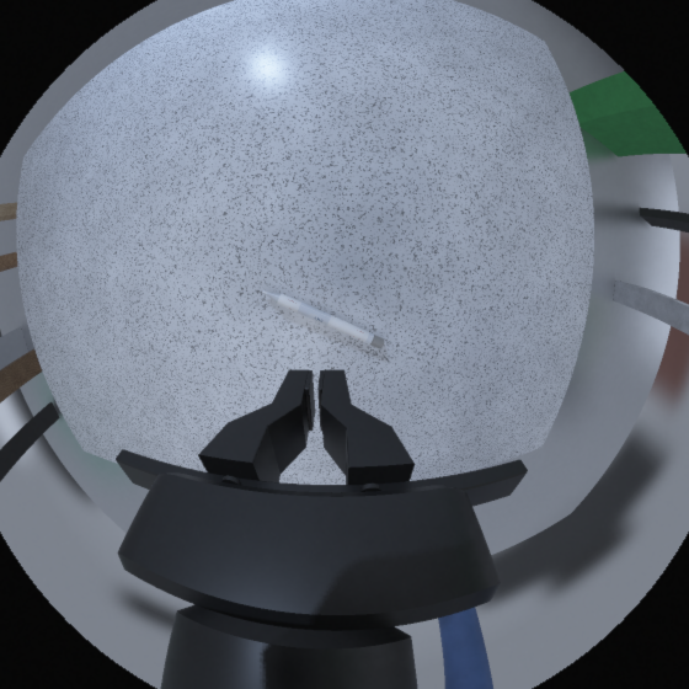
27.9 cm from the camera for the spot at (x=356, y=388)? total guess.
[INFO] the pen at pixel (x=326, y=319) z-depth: 19.5 cm
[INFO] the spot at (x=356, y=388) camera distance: 23.2 cm
